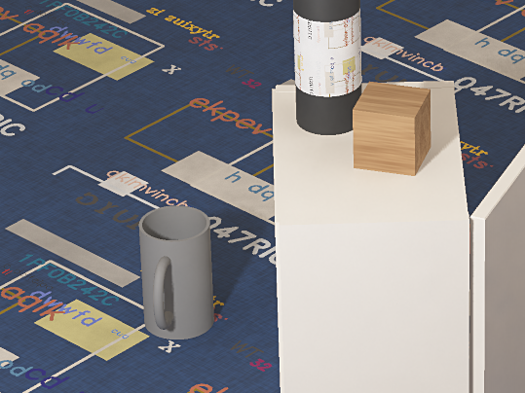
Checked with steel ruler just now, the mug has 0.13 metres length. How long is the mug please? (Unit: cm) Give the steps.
Real span = 13.0 cm (given)
Answer: 13.0 cm
